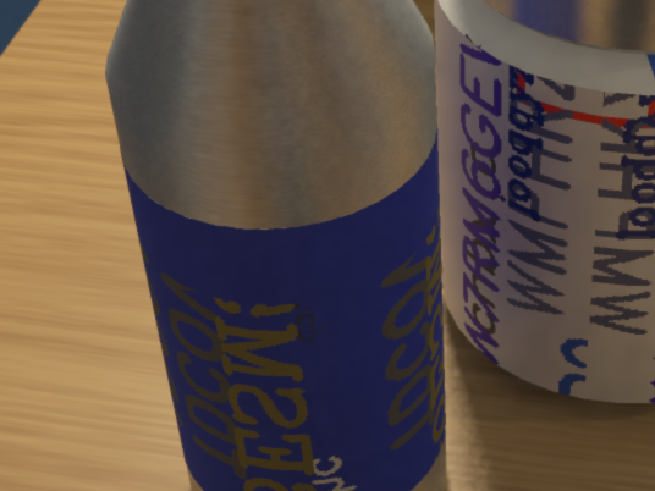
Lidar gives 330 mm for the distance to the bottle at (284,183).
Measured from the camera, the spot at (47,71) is 619 mm away.
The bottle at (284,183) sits 330 mm from the camera.
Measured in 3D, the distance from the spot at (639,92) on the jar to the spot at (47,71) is 307 mm.
